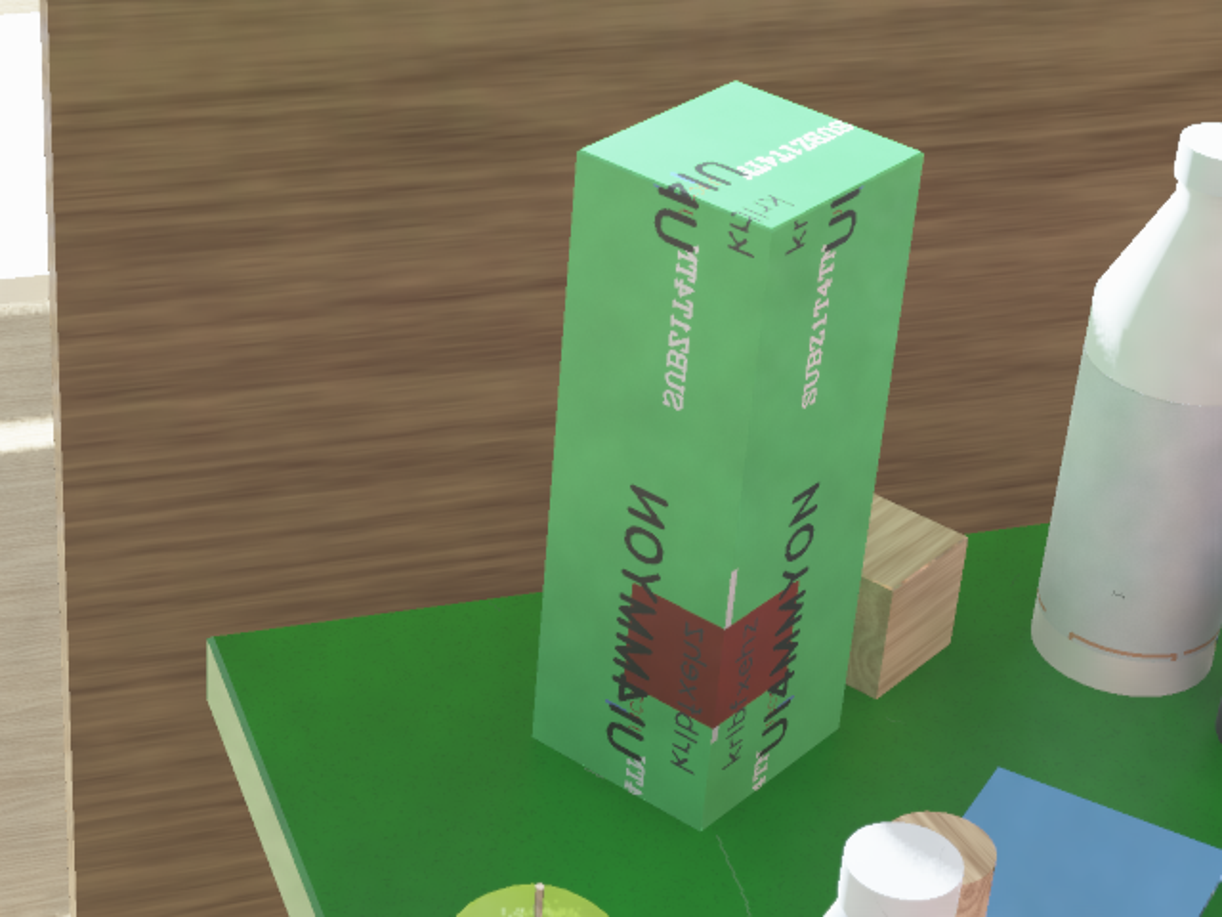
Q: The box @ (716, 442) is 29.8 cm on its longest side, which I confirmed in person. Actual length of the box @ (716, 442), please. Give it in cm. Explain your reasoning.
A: Actual size = 29.8 cm (your figure)
No estimate is needed, so the answer is 29.8 cm.
